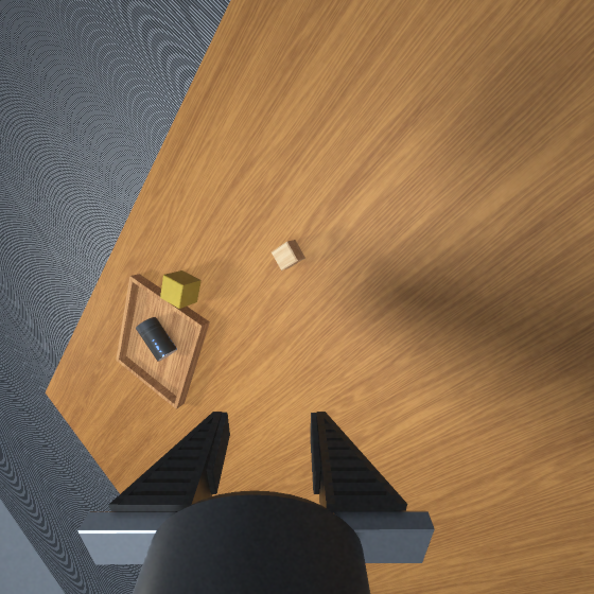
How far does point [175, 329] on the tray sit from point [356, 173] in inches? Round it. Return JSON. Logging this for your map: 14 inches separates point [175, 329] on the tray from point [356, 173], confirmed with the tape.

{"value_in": 14}

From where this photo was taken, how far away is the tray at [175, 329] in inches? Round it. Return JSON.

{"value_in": 19}

